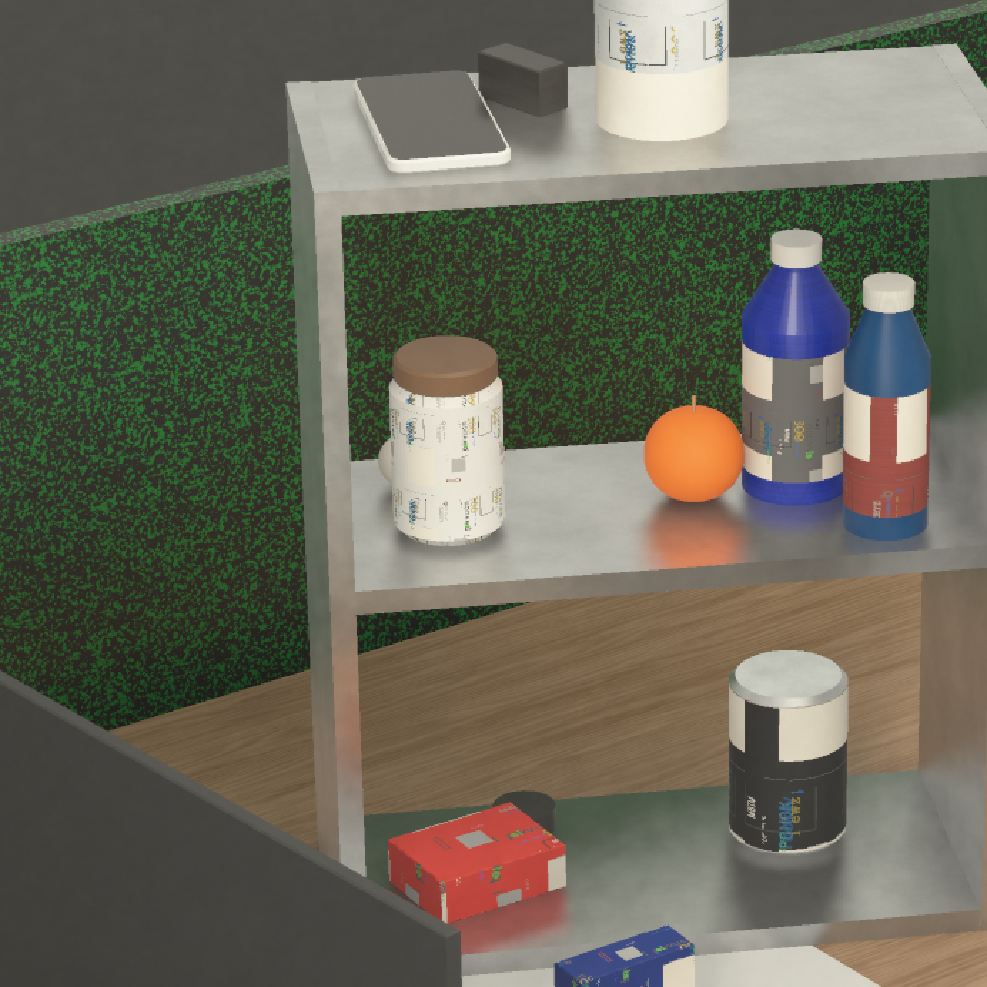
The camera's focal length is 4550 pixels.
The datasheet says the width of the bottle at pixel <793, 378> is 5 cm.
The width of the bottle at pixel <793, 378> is 5 cm.
